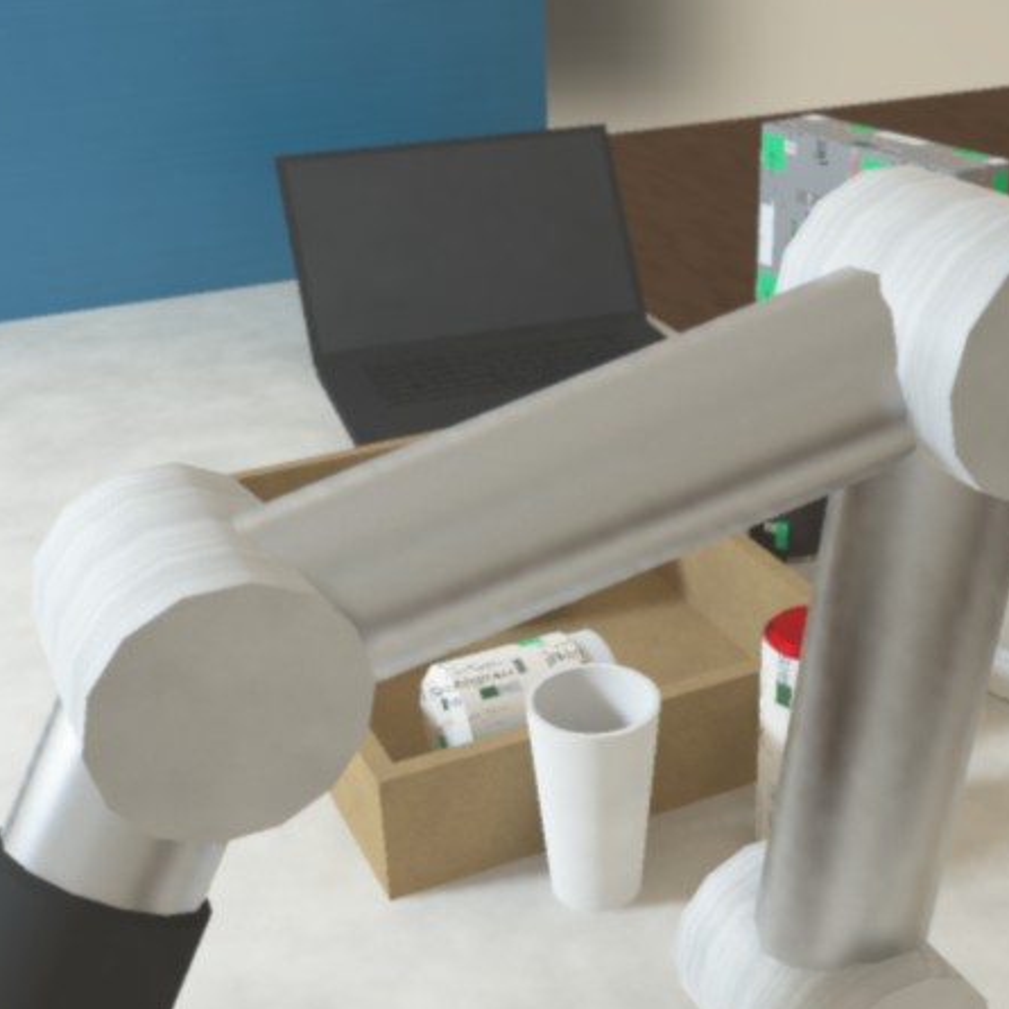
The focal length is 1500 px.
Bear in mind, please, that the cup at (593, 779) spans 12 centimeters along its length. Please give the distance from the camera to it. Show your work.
True span = 12.0 cm (given)
Endpoints: (592, 663), (592, 910)
Apparent span = 910 - 663 = 247 px
Depth = focal length · true span / apparent span = 1500 · 12.0 / 247 = 72.9 cm
